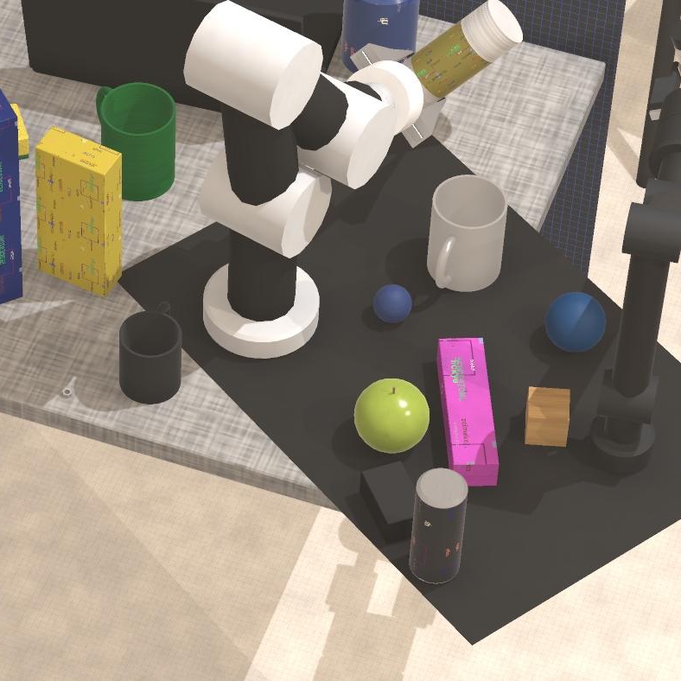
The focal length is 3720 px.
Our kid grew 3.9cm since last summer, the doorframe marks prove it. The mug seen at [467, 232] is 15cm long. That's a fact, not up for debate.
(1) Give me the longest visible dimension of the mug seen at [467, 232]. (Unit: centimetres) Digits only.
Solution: 15
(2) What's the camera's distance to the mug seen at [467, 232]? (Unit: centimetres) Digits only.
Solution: 472
